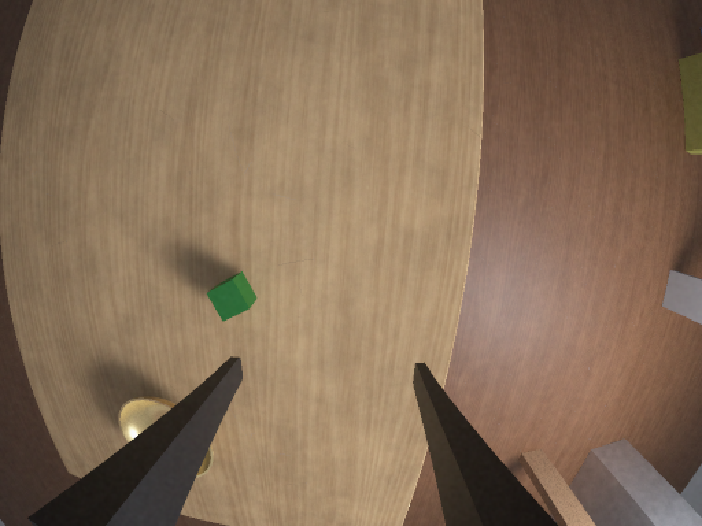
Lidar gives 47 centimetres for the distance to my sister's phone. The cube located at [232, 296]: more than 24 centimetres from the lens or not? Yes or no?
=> yes
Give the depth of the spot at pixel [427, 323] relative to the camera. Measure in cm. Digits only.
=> 33.8
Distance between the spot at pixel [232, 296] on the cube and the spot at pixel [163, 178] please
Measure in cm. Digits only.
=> 14.4
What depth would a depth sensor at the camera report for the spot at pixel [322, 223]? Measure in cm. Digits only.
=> 31.2
